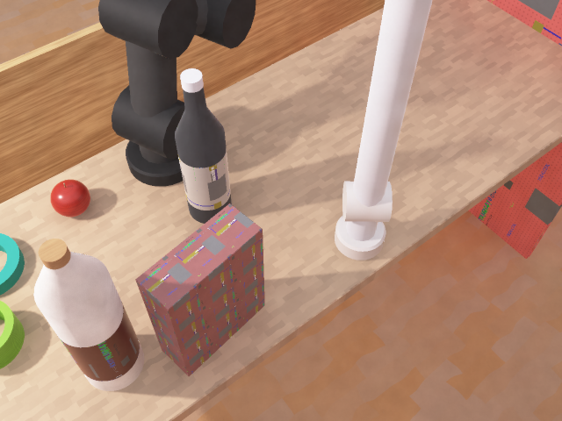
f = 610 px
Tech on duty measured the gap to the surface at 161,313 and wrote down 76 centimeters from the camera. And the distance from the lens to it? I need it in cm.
76 cm

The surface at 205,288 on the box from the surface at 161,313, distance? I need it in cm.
roughly 6.4 cm

